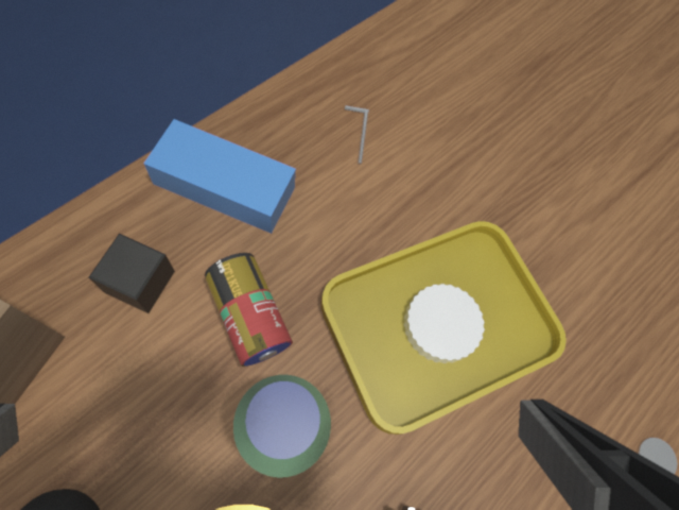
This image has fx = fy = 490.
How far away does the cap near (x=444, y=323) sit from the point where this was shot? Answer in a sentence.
It's about 312 mm away.
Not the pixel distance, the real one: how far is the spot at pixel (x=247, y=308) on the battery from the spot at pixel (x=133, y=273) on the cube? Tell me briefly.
About 70 mm apart.
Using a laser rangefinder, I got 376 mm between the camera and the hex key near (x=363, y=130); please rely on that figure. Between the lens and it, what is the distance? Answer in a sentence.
The depth is 376 mm.
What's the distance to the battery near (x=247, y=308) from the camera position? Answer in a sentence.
The depth is 282 mm.
